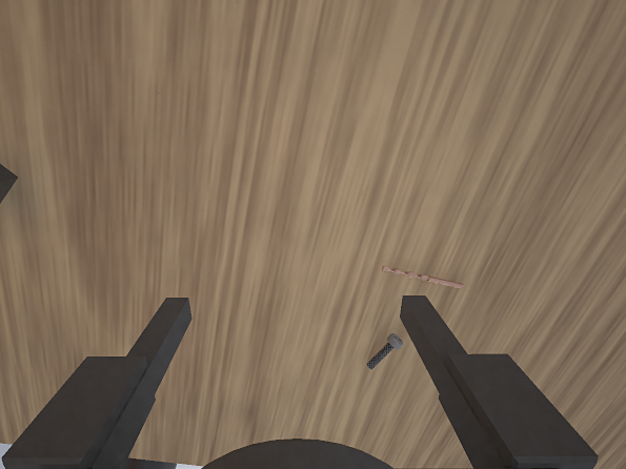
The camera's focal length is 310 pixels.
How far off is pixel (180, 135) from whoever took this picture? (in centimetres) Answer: 17.9
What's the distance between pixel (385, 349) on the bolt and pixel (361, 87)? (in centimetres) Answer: 18.7
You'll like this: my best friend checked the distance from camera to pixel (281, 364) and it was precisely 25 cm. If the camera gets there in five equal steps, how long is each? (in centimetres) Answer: 5
